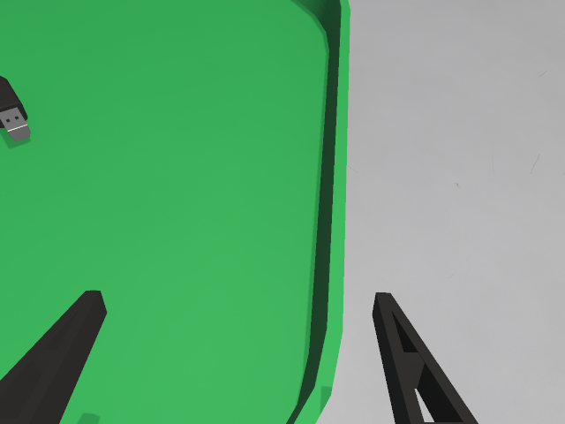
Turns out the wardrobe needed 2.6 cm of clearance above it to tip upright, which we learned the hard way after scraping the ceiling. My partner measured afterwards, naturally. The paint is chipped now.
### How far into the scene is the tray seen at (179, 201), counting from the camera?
18.5 cm

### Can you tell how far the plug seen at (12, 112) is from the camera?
18.6 cm

